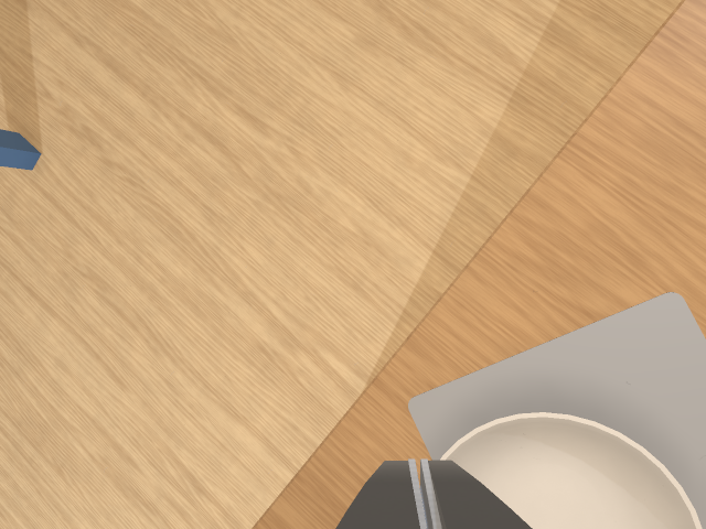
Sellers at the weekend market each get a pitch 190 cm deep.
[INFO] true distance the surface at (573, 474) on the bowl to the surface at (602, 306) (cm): 11.8
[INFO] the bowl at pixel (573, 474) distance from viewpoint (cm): 38.9
